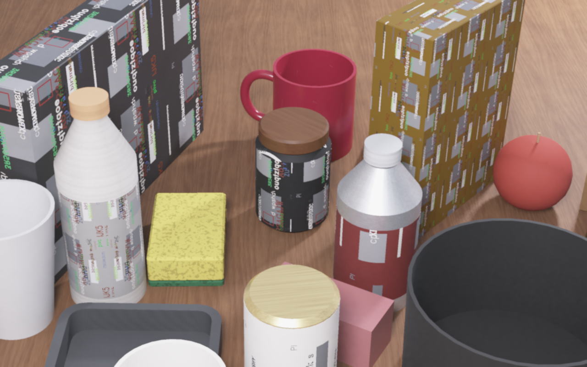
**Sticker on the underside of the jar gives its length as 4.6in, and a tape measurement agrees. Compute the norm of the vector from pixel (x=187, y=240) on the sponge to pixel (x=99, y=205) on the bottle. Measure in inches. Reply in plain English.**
The segment joining pixel (x=187, y=240) on the sponge and pixel (x=99, y=205) on the bottle has a length of 4.6in.

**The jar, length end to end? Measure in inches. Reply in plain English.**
The overall length of the jar works out to 4.6in.

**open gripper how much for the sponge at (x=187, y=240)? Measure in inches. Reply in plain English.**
The span of the sponge at (x=187, y=240) from edge to edge is 2.6in.

